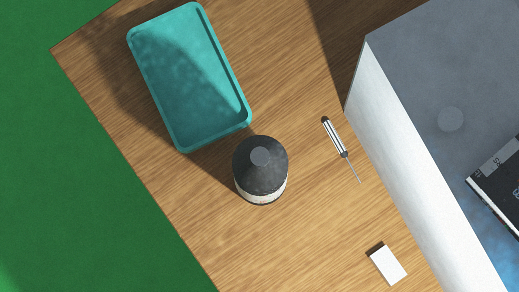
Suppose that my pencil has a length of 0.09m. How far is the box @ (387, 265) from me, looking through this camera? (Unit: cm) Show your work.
Physical size ≈ 6.0 cm
Edges: (377, 251), (398, 280)
Size in pixels = √((398 − 377)² + (280 − 251)²) = 36 px
Focal length ≈ 1600 px
Distance from the camera = focal length × physical size ÷ size in pixels = 1600 × 6.0 ÷ 36 = 266.7 cm
